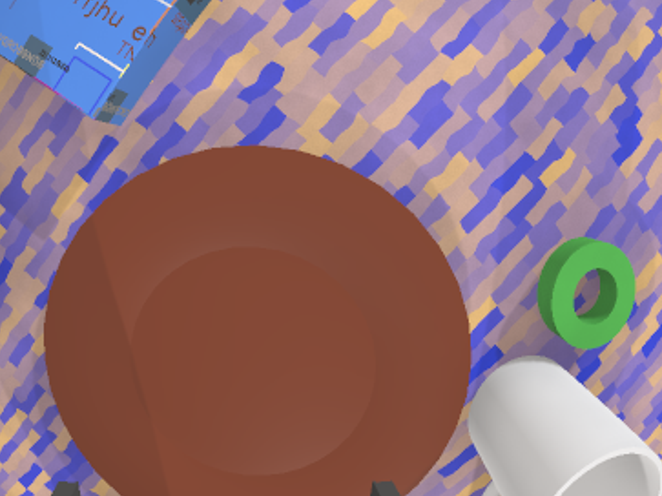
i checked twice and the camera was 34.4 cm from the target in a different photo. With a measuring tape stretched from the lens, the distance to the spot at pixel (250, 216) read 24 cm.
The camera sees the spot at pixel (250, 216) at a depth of 24 cm.
